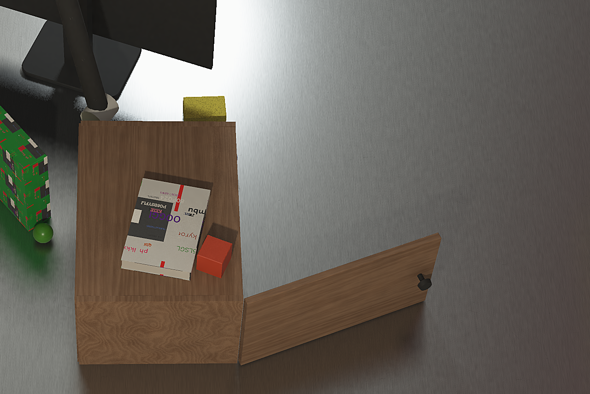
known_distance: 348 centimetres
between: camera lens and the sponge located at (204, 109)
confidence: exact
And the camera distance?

348 centimetres

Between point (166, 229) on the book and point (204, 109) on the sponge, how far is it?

50 centimetres

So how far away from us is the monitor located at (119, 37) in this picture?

348 centimetres

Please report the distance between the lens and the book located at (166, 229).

305 centimetres

